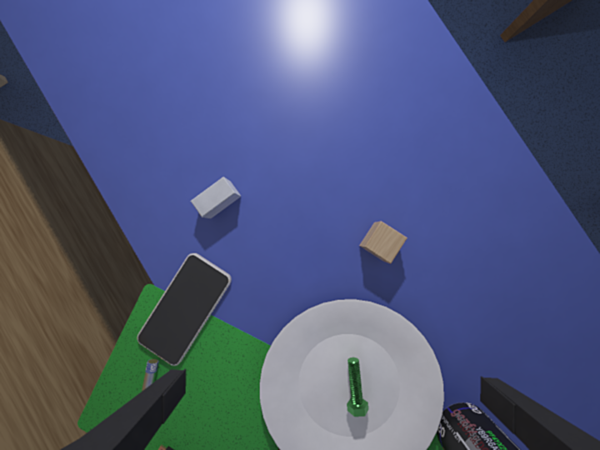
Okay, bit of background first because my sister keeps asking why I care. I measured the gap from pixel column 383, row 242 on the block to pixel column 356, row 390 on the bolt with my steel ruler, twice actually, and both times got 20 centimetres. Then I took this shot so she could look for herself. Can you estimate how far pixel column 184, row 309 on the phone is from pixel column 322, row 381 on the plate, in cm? 22
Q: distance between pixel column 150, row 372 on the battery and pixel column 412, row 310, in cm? 37.9
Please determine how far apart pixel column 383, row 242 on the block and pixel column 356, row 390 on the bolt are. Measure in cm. 20
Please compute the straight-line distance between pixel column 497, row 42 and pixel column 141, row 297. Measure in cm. 170.6
